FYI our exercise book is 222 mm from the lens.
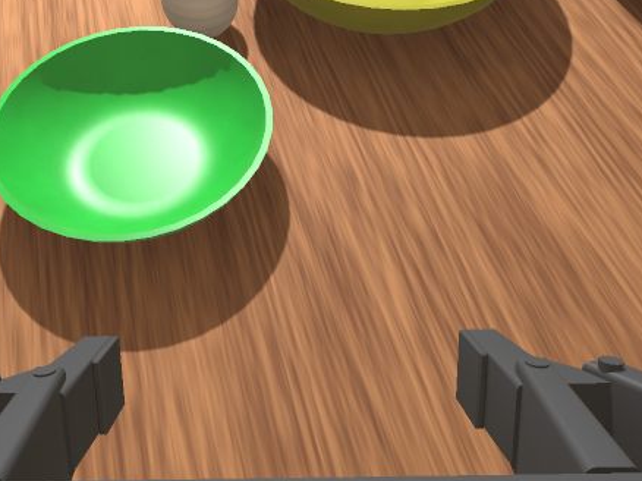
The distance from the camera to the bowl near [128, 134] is 265 mm.
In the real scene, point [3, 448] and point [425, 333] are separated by 173 mm, point to point.
